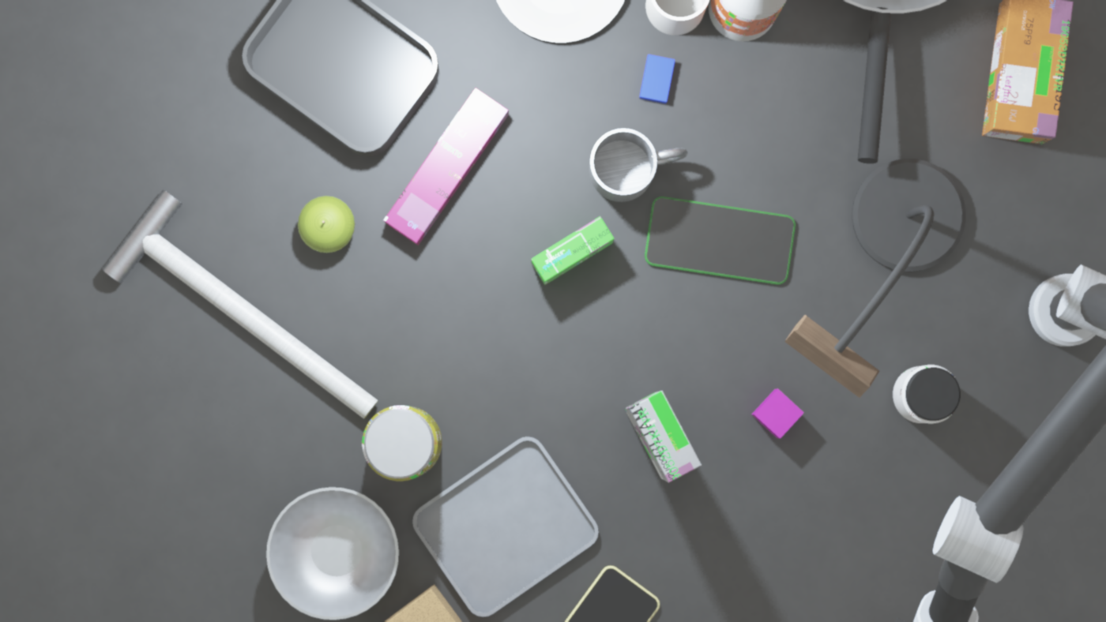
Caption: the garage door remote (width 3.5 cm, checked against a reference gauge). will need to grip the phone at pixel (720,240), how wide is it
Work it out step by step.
Distance ≈ 276.2 cm
Edge pixels: (714, 275), (725, 206)
Size in pixels = √((725 − 714)² + (275 − 206)²) = 70 px
Focal length ≈ 2520 px
Actual size = distance × size in pixels / focal length = 276.2 × 70 / 2520 = 7.7 cm
